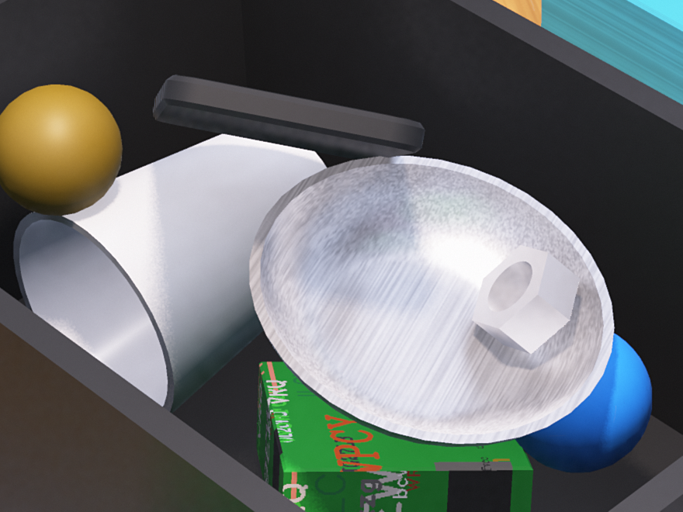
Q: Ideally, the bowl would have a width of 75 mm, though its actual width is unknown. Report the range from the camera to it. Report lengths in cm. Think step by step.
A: Real size ≈ 10.3 cm
Endpoints: (257, 232), (604, 371)
Size in pixels = √((604 − 257)² + (371 − 232)²) = 374 px
Focal length ≈ 2930 px
Distance from the camera = focal length × real size / size in pixels = 2930 × 10.3 / 374 = 80.7 cm
